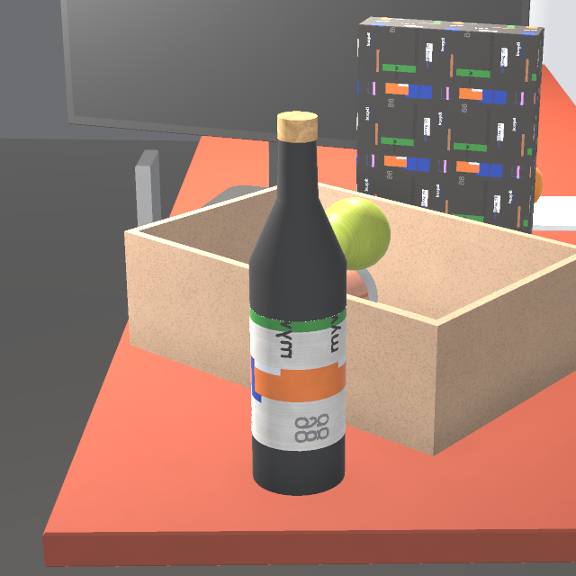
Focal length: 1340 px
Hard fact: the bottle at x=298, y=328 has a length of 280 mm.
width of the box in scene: 179 mm.
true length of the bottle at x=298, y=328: 280 mm.
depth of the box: 1302 mm.
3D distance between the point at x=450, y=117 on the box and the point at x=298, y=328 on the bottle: 430 mm.
